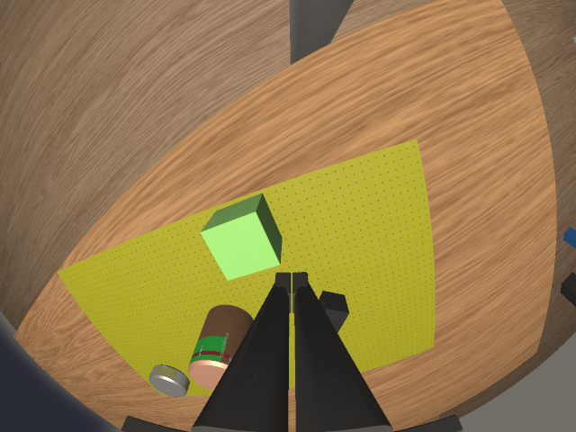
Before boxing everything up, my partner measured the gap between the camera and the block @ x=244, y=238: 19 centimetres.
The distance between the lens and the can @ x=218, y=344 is 21.6 centimetres.
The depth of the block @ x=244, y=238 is 19 centimetres.
